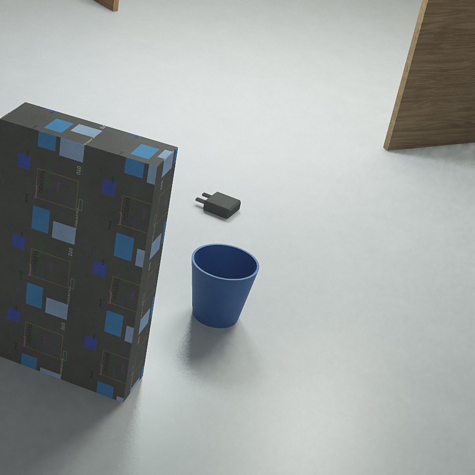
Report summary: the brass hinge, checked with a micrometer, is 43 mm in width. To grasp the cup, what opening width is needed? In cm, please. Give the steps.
Depth ~ 128.6 cm
Endpoints: (192, 286), (251, 286)
Apparent span = 251 - 192 = 59 px
Focal length ~ 1010 px
Physical span = depth * apparent span / focal length = 128.6 * 59 / 1010 = 7.5 cm
